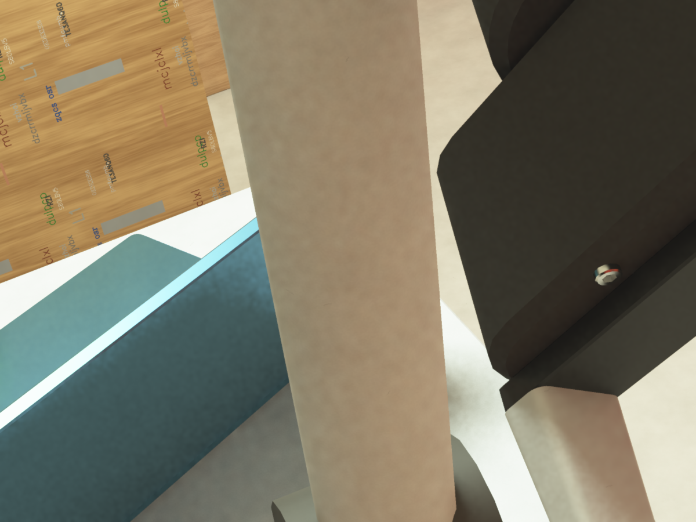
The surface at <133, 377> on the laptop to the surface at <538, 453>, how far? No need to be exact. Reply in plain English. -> Just about 44cm.
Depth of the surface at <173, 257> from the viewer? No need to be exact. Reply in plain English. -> About 99cm.
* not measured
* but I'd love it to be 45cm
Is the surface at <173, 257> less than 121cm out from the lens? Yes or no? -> Yes.
